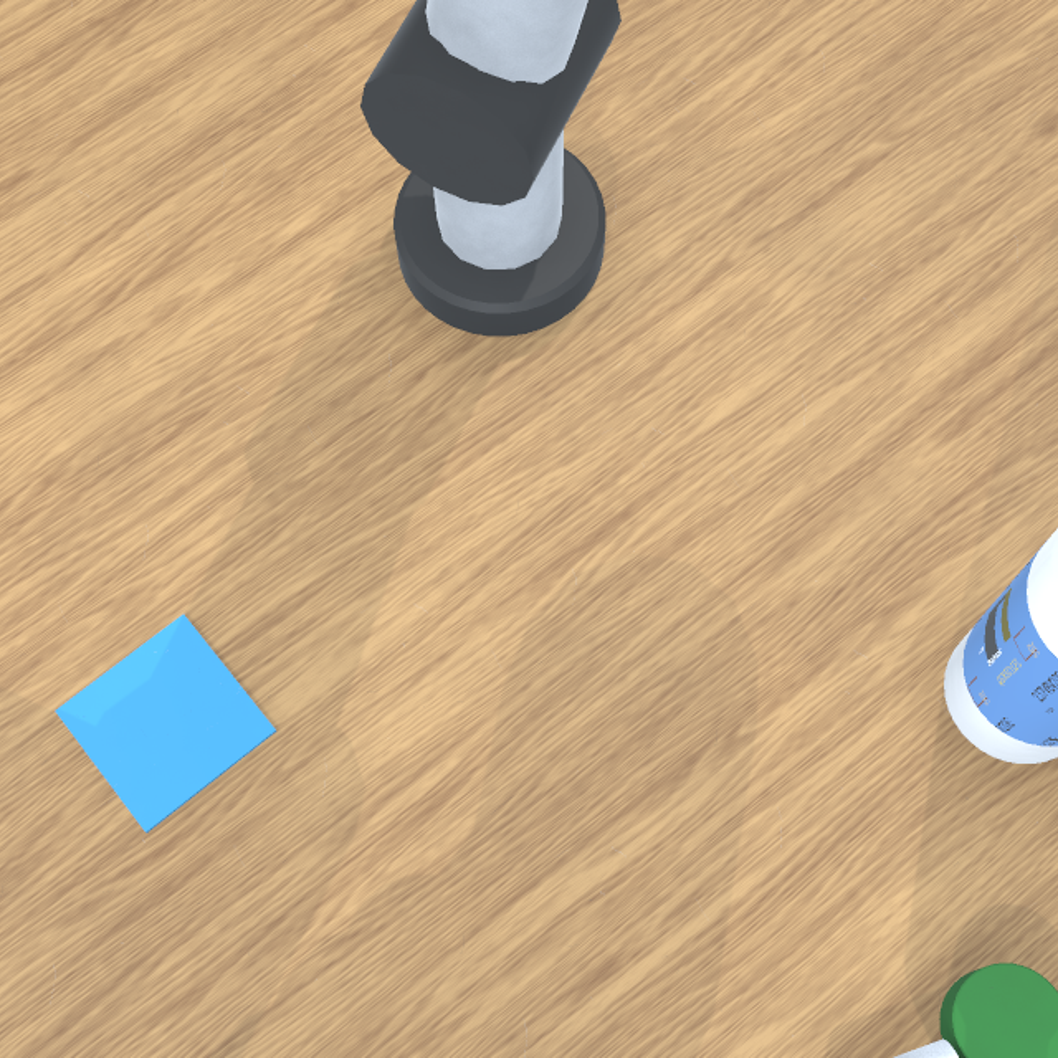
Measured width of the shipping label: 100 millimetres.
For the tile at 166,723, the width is 80 millimetres.
